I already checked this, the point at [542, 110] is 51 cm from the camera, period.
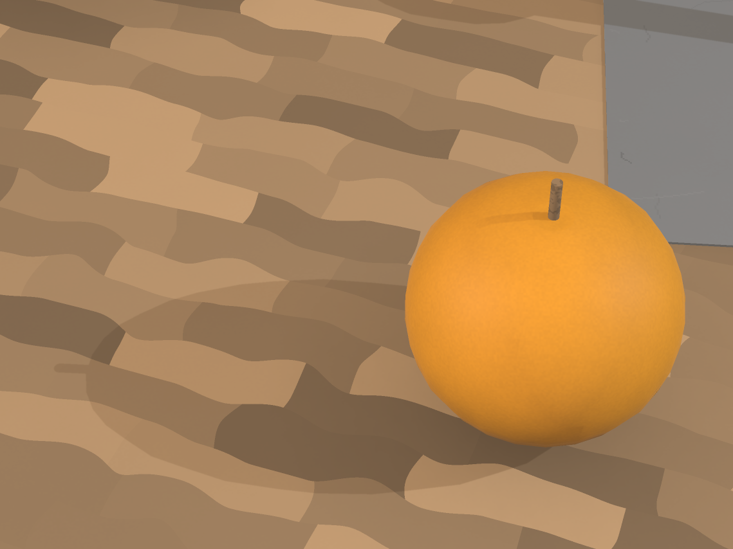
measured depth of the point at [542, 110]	51 cm.
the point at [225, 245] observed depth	47 cm.
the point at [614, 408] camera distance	39 cm.
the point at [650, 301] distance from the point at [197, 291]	13 cm.
